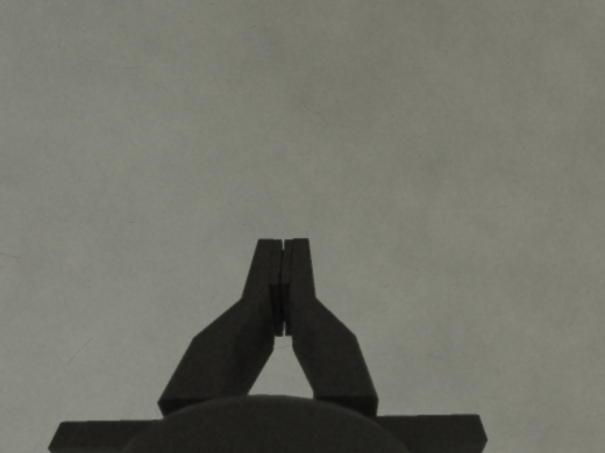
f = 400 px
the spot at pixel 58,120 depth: 19 cm
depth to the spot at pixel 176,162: 20.4 cm
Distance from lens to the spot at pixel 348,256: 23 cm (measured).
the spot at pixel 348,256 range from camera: 23 cm
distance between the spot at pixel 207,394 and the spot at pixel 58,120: 16.8 cm
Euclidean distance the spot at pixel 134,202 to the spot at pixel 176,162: 2.9 cm
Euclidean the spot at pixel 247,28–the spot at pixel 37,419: 21.8 cm
